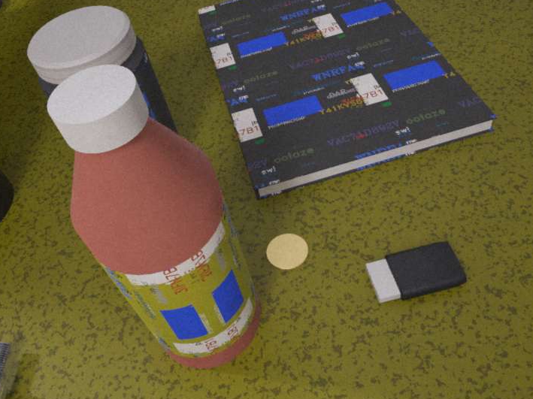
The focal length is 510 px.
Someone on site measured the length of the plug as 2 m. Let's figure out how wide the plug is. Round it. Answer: 1 in.
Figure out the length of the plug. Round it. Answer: I think there's been a mix-up: it looks like 2 in, not 2 m.
